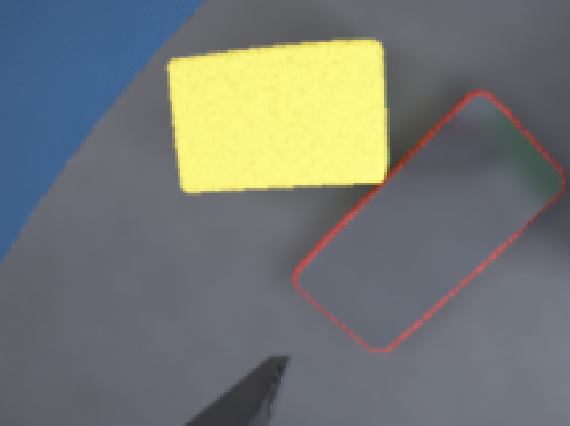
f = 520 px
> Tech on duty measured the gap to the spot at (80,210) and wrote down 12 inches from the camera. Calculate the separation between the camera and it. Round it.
12 inches
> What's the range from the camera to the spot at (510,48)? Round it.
~9 inches
